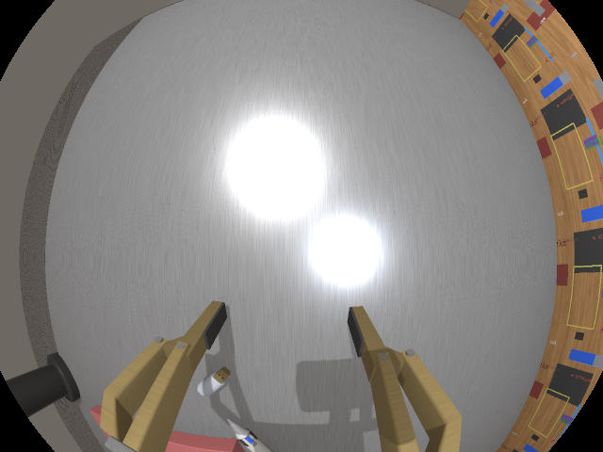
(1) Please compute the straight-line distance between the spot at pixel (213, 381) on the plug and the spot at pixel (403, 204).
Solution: 20.8 centimeters.
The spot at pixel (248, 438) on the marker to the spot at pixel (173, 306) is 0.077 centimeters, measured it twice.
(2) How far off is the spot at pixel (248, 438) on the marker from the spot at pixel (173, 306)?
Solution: I think there's been a mix-up: it looks like 13.7 centimeters, not 0.077 centimeters.
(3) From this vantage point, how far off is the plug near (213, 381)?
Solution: 12.1 centimeters.
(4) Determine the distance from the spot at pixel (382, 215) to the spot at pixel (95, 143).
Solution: 34.7 centimeters.
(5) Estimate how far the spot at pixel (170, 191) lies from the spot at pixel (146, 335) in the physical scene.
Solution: 13.4 centimeters.
